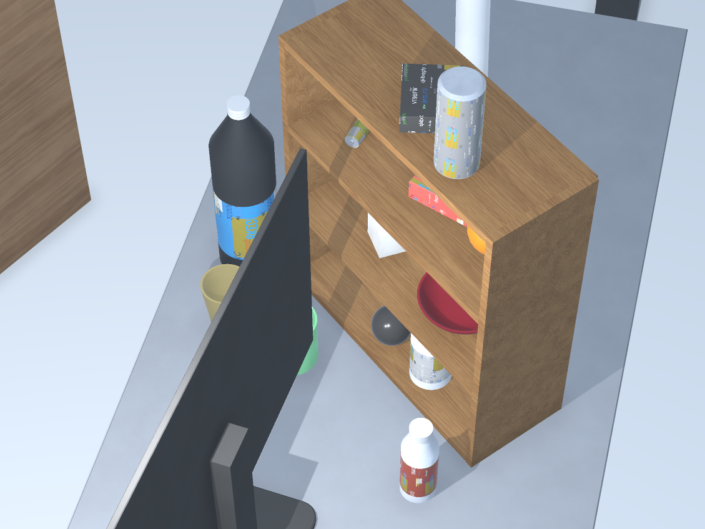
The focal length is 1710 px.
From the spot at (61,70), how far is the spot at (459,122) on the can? 1.63 meters
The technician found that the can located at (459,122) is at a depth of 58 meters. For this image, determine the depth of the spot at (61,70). 3.33 meters
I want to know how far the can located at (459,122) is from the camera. I think there's been a mix-up: it looks like 1.87 meters, not 58 meters.
